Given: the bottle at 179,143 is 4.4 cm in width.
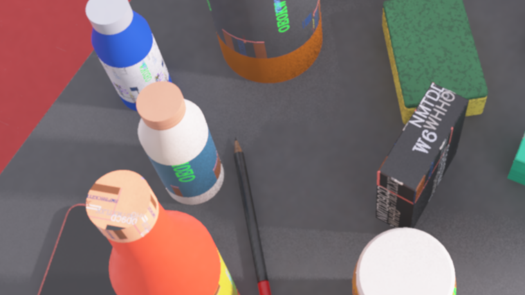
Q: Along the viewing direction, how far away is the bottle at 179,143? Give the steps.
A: Actual span ≈ 4.4 cm (as stated)
Edges: (148, 157), (207, 127)
Span in the image = sqrt((207 - 148)^2 + (157 - 127)^2) = 66 px
Focal length ≈ 800 px
Depth = focal length * actual span / span in the image = 800 * 4.4 / 66 = 53.3 cm
